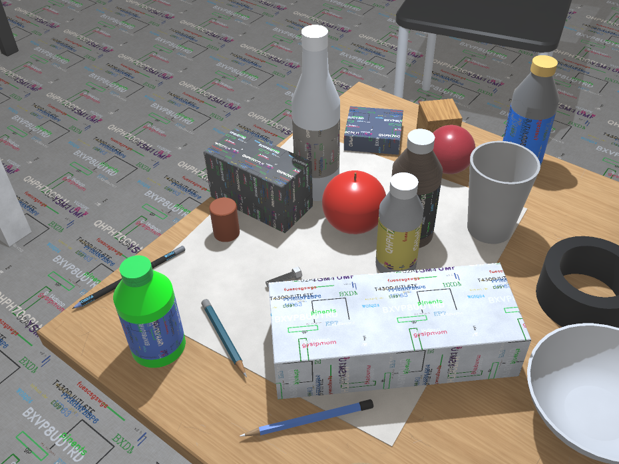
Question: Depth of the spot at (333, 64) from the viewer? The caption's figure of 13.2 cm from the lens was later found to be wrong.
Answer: About 254 cm.

